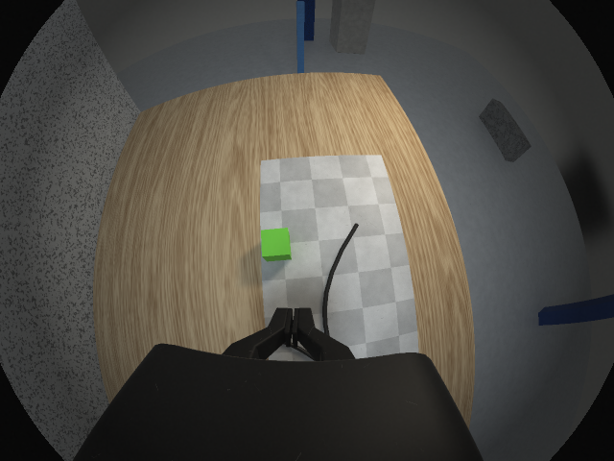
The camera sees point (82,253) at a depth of 26 cm.
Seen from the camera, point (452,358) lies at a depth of 25 cm.
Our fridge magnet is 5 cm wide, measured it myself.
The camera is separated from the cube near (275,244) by 28 cm.
